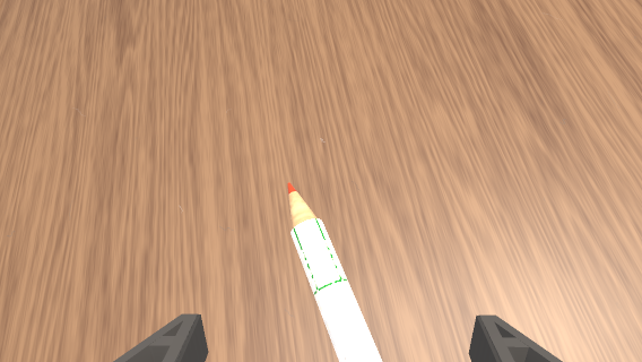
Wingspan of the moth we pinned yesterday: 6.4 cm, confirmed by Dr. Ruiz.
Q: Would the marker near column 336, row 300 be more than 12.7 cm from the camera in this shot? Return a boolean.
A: true
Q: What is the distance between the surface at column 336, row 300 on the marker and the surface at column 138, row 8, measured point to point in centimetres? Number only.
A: 25.8
